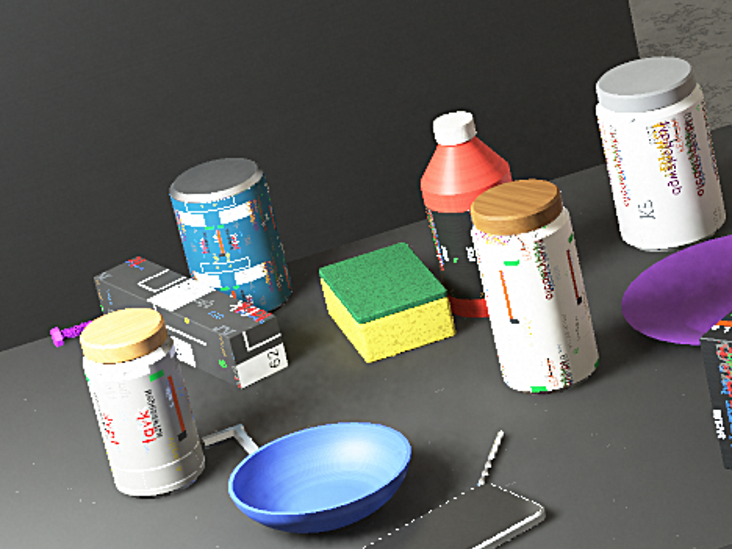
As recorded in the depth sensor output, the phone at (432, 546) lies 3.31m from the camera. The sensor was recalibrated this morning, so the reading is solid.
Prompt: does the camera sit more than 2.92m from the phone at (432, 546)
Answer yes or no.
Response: Yes

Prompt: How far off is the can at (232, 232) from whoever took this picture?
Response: 3.81m

